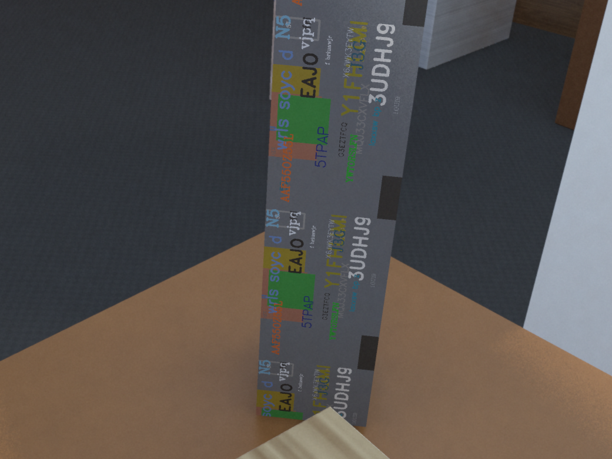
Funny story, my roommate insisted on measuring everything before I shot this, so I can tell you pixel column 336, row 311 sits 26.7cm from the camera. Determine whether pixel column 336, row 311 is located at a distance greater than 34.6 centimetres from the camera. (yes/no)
No

